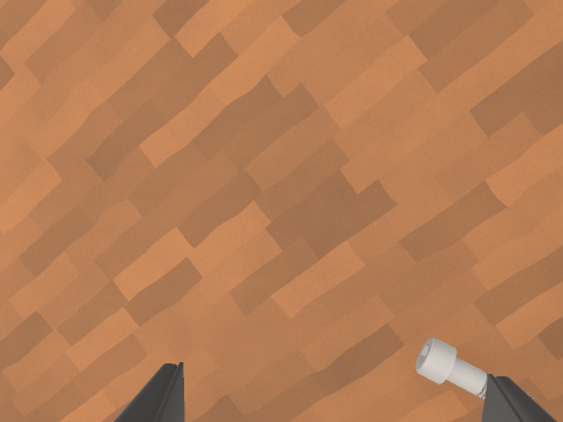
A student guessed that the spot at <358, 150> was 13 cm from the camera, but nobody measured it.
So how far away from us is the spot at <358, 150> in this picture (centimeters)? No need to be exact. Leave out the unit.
16

